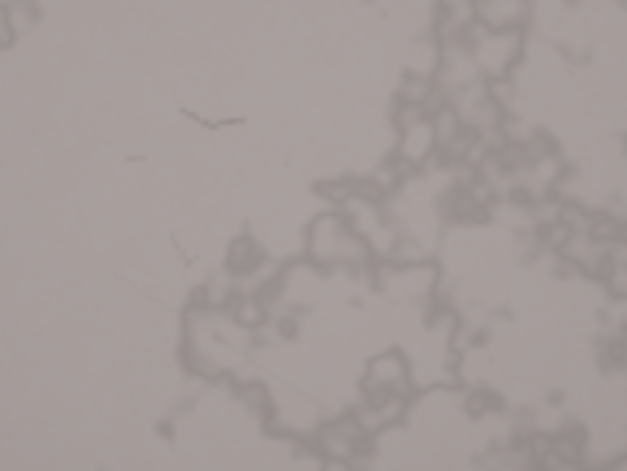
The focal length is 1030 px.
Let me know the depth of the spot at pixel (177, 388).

About 147 mm.

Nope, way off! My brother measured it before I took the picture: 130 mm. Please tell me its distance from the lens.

130 mm.

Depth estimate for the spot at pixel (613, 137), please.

About 132 mm.

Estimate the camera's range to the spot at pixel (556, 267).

About 132 mm.

